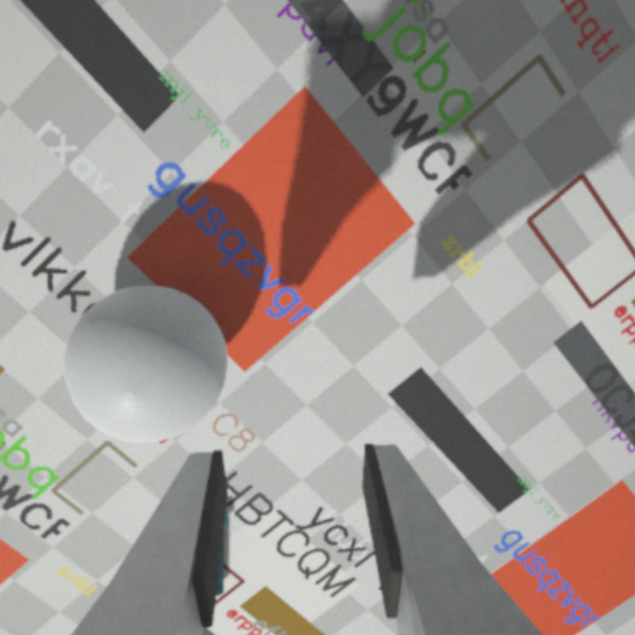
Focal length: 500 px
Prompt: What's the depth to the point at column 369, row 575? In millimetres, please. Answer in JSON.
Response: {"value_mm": 192}

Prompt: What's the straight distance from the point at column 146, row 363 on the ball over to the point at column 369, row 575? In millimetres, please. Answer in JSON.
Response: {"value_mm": 130}

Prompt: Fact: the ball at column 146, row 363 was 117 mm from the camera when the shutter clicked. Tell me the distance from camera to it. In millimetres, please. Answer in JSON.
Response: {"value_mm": 117}

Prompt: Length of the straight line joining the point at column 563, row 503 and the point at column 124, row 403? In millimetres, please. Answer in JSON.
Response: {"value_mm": 164}

